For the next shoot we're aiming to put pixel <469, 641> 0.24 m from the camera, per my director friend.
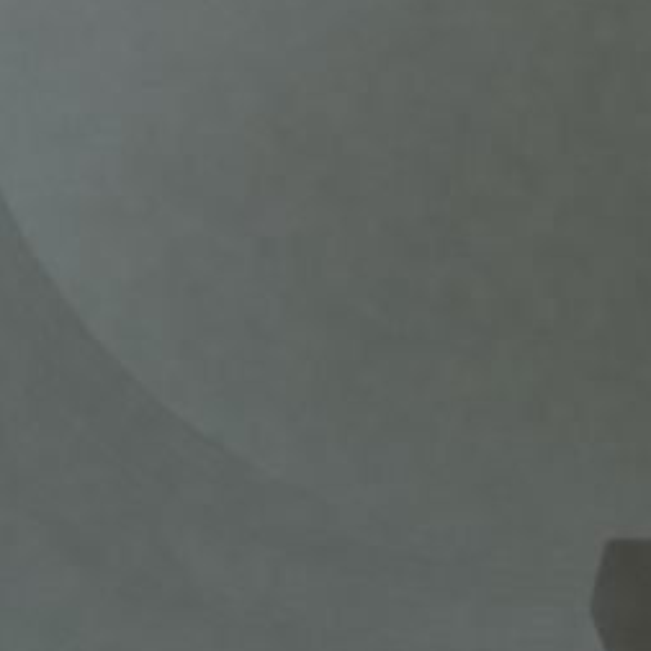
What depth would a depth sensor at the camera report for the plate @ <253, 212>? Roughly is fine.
Approximately 0.12 m

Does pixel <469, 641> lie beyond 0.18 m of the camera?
No

